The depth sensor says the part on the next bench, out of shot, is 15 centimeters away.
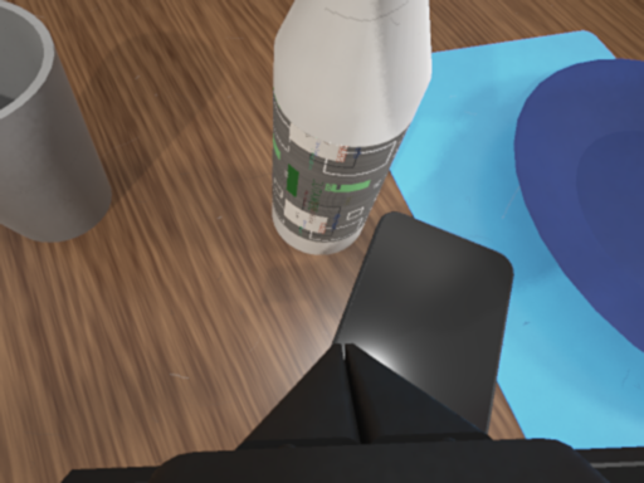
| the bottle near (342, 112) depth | 11 centimeters |
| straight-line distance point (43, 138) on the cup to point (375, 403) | 14 centimeters |
